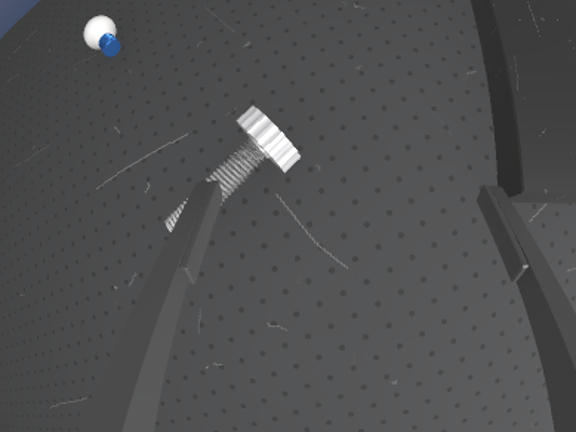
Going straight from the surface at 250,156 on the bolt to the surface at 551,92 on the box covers 136 millimetres.
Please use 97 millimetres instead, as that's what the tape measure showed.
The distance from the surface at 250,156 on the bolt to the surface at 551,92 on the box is 97 millimetres.
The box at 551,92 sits 69 millimetres from the camera.
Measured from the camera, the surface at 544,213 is 81 millimetres away.
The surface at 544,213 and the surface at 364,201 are 63 millimetres apart.
